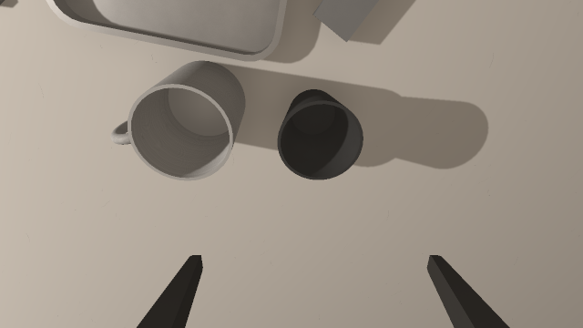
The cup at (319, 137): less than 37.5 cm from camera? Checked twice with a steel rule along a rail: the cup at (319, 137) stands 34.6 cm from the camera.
Yep
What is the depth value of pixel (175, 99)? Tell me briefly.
The distance between the lens and pixel (175, 99) is 33.2 cm.
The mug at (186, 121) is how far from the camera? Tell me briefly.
The z-distance from the camera to the mug at (186, 121) is 34.3 cm.
